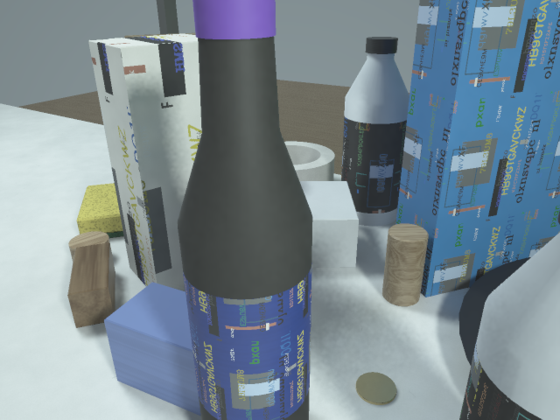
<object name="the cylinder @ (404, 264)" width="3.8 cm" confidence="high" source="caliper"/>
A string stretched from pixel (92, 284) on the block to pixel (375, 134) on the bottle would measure 38.1 cm.
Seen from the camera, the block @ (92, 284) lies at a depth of 45.6 cm.
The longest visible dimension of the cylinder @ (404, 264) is 8.7 cm.
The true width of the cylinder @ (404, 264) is 3.8 cm.
